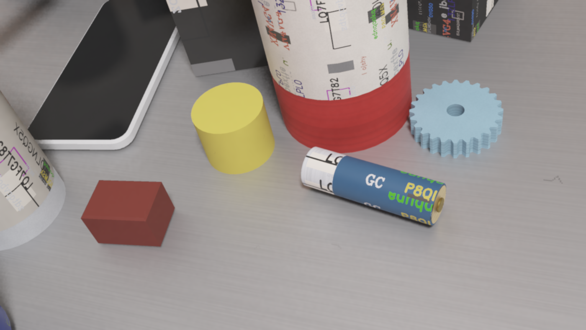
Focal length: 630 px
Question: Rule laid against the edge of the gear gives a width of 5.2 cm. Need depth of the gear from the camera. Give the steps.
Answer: Physical size ≈ 5.2 cm, as given
Edges: (409, 119), (502, 119)
Size in pixels = 502 − 409 = 93 px
Depth = focal length × physical size / size in pixels = 630 × 5.2 / 93 = 35.2 cm
